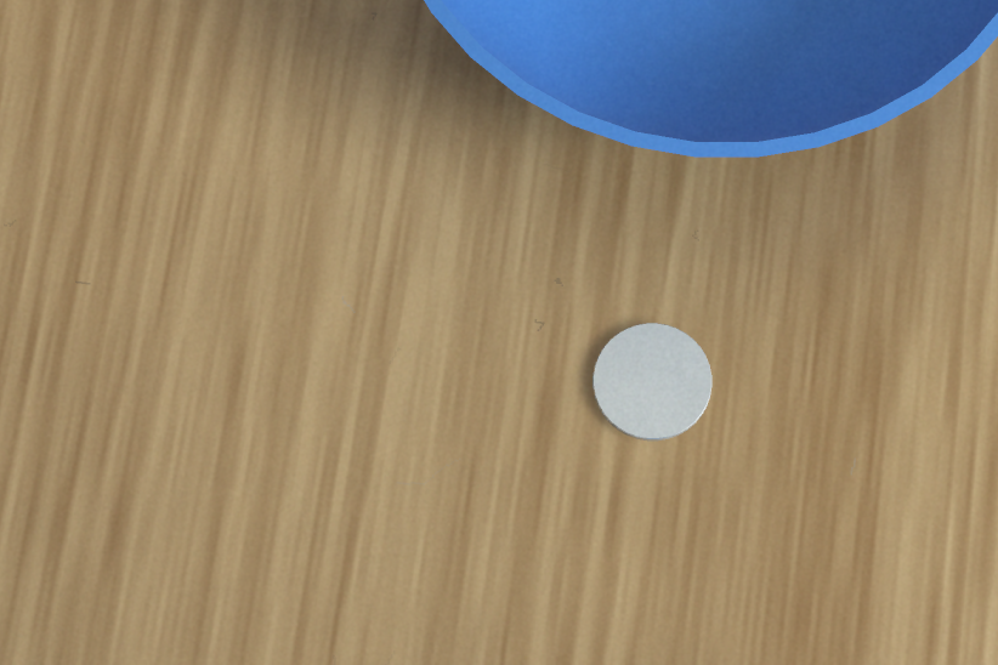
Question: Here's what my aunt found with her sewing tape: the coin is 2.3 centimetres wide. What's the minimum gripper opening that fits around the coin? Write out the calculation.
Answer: Physical size ≈ 2.3 cm (your figure)
So the width is 2.3 cm.
